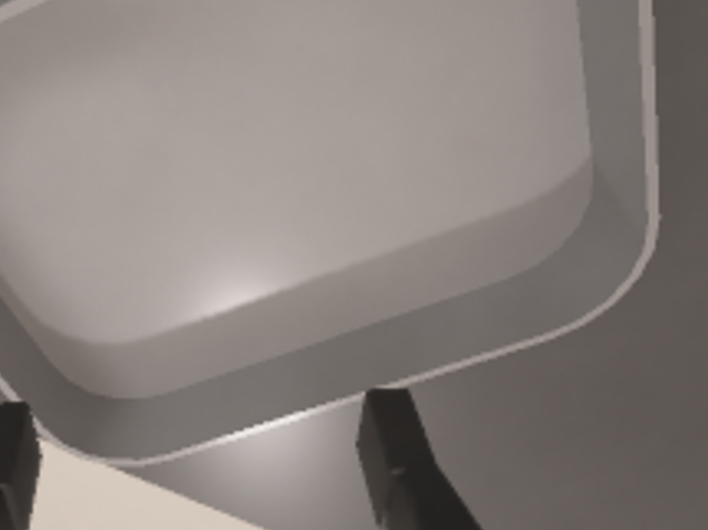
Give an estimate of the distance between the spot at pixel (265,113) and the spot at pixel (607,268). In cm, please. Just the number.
13.5
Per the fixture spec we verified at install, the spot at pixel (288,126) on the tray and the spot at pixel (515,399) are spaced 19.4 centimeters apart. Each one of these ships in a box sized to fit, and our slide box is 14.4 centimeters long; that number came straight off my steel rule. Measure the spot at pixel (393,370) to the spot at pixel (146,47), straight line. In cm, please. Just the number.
15.7
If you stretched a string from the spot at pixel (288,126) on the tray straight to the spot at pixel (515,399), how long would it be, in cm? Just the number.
19.4
